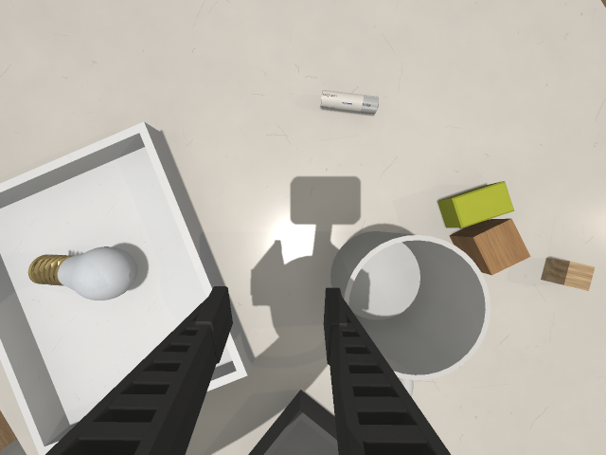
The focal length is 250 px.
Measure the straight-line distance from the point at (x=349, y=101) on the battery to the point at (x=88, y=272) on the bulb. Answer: 10 inches
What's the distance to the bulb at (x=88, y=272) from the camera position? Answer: 7.4 inches
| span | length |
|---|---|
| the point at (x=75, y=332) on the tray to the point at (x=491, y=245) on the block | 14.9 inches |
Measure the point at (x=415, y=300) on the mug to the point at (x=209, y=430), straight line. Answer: 9.1 inches
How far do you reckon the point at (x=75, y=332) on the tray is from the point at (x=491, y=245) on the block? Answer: 14.9 inches
